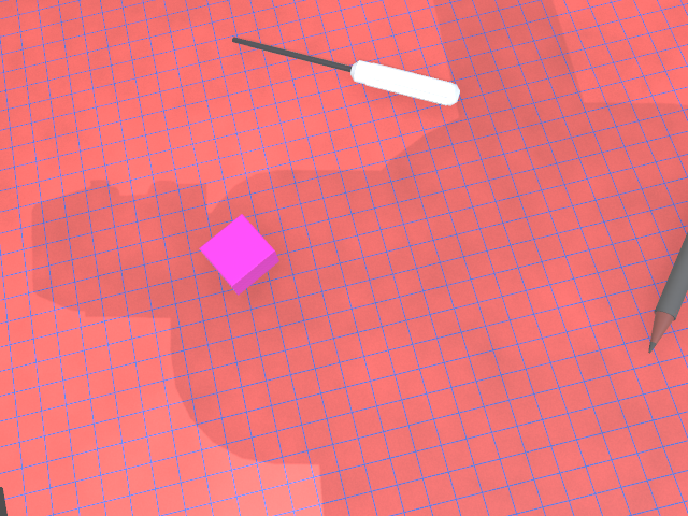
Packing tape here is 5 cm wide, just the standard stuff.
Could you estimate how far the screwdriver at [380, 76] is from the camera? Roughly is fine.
~38 cm
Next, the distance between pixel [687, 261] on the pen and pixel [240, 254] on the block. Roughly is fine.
~22 cm
